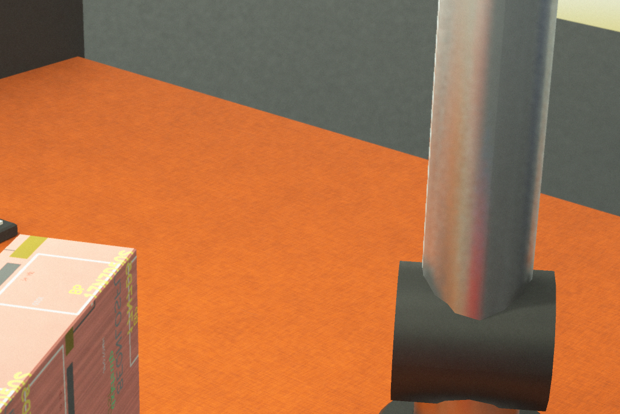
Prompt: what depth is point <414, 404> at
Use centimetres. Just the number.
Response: 107.2

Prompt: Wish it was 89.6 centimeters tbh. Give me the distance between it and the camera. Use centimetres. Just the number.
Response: 107.2

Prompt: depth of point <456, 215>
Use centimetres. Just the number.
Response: 98.9

